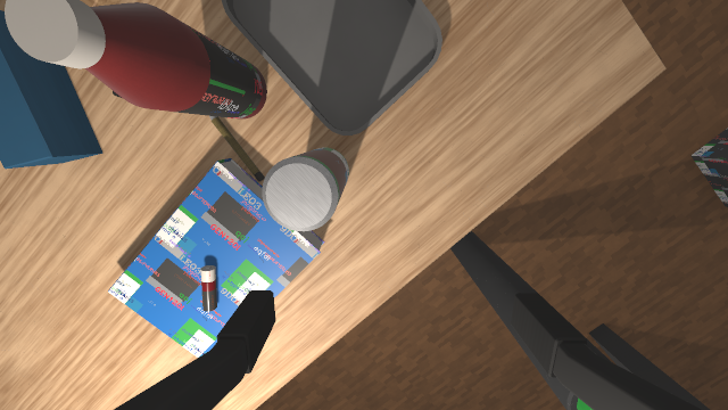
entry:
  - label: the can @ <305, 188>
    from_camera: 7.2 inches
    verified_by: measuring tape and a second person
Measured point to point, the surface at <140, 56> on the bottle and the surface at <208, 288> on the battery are 8.9 inches apart.
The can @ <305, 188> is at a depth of 7.2 inches.
